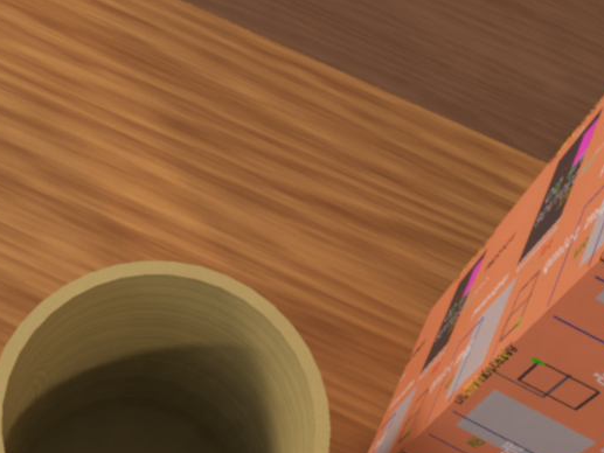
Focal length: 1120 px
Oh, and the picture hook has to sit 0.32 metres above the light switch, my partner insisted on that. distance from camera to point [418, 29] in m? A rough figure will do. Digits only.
1.32

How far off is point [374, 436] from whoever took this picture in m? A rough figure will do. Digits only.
0.31

